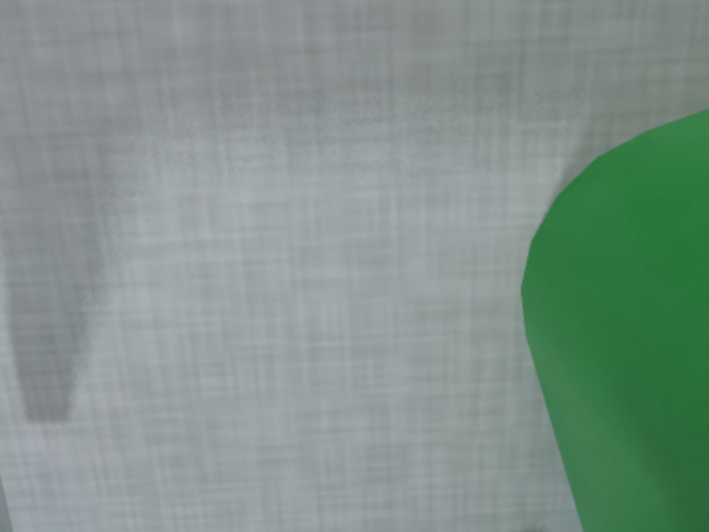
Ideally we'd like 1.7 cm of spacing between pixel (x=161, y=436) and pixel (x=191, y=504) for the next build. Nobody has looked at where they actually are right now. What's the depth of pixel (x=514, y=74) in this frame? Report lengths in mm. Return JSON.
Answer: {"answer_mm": 76}
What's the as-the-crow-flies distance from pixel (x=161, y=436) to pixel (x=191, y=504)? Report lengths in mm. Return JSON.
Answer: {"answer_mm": 14}
